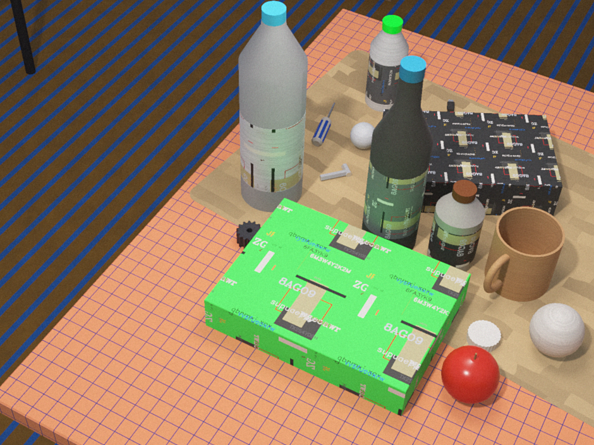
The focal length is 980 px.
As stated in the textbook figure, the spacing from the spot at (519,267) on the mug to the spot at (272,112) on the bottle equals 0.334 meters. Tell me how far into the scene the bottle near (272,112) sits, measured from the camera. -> 1.126 meters
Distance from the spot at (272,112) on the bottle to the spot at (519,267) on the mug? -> 0.334 meters
